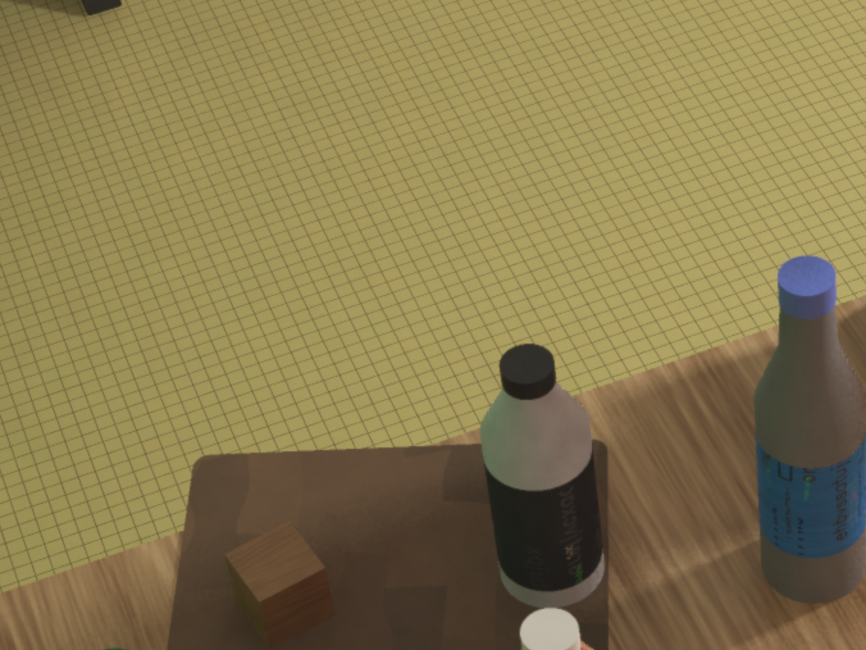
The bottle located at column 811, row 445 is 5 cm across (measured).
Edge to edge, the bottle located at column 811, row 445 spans 5 cm.
